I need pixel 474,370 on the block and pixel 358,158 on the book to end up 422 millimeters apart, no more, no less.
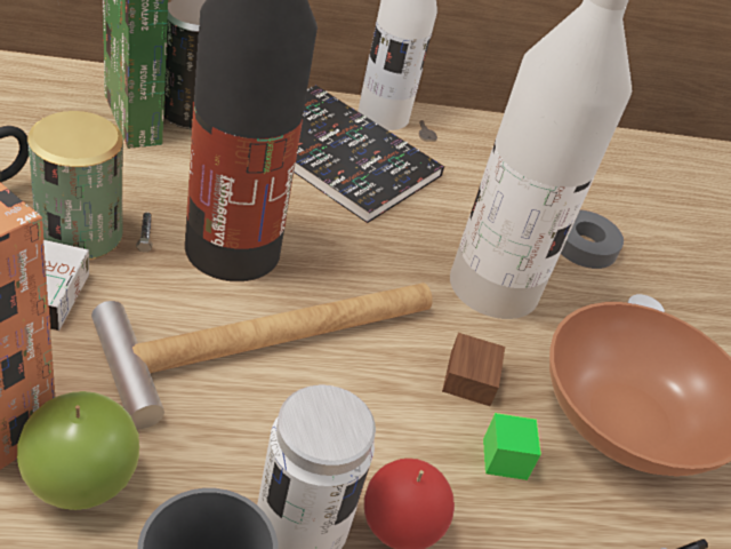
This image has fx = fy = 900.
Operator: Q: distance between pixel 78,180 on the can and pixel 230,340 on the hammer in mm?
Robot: Approx. 176 millimeters
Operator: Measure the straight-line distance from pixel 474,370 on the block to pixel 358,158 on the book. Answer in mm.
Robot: Approx. 303 millimeters
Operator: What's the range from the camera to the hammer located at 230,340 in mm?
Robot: Approx. 722 millimeters
